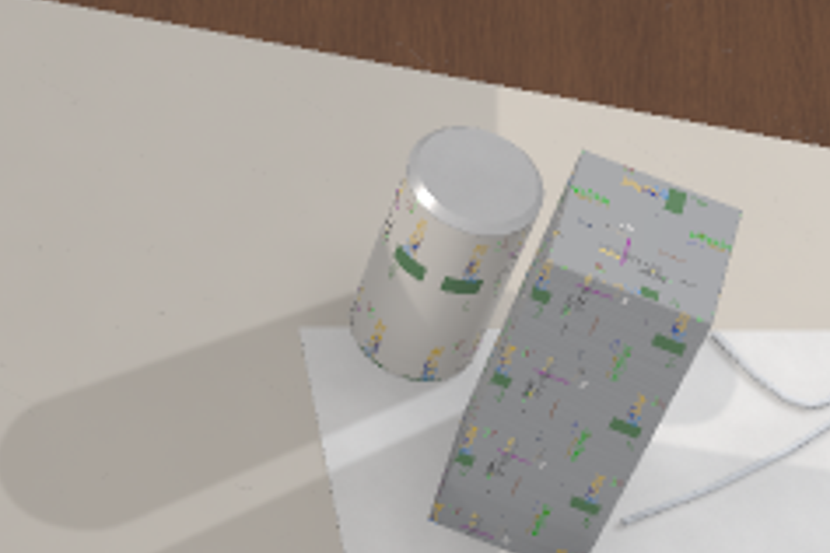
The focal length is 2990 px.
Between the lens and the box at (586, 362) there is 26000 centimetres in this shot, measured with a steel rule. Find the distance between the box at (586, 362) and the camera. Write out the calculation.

26000 centimetres can't be right, so I'll go by the picture.
True span ≈ 7.9 cm
Edge pixels: (501, 328), (667, 402)
Apparent span = sqrt((667 - 501)^2 + (402 - 328)^2) = 182 px
Distance from the camera = focal length * true span / apparent span = 2990 * 7.9 / 182 = 129.8 cm
